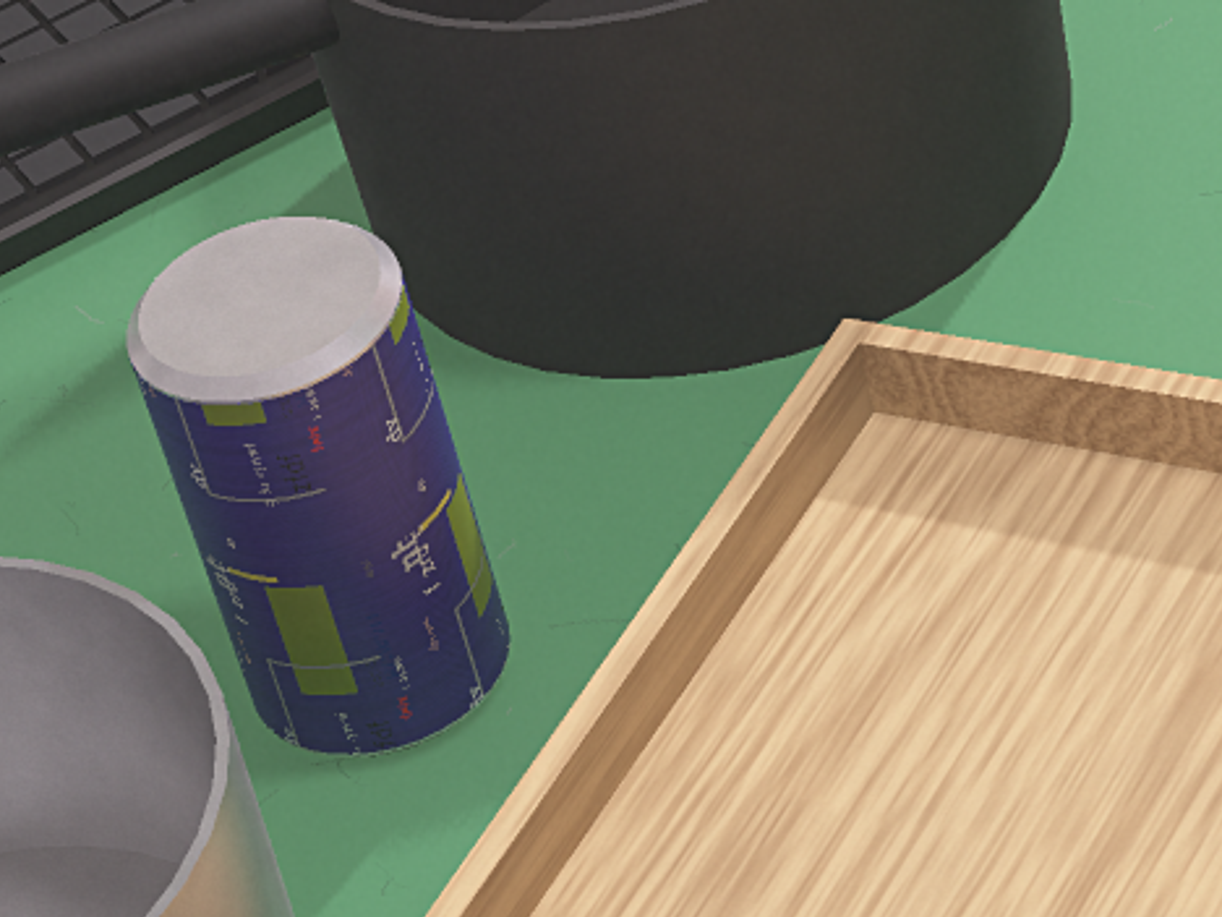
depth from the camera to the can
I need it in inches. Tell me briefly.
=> 40.4 inches.
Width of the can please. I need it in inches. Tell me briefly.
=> 2.5 inches or so.
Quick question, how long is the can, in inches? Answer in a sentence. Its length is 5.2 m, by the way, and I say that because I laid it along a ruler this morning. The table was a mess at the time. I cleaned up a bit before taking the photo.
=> It looks closer to 5.2 inches, so I'd double-check that 5.2 m.
